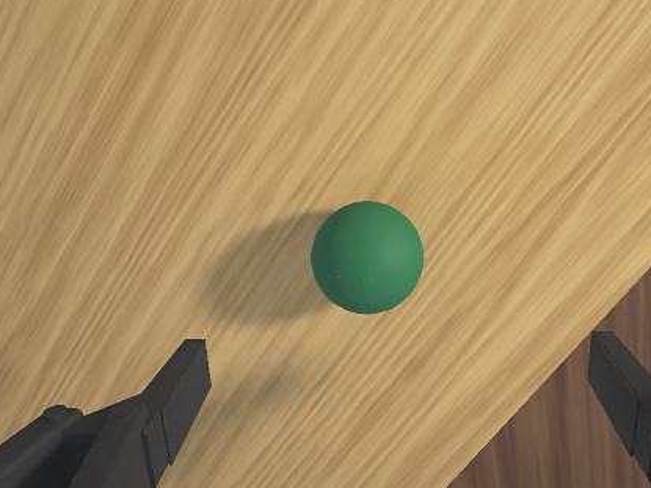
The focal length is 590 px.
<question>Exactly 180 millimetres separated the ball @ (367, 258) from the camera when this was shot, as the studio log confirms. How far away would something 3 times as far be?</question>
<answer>540 millimetres</answer>
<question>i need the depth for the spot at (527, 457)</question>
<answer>249 millimetres</answer>
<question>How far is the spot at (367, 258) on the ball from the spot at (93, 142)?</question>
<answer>107 millimetres</answer>
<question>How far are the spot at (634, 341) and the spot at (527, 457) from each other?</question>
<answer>69 millimetres</answer>
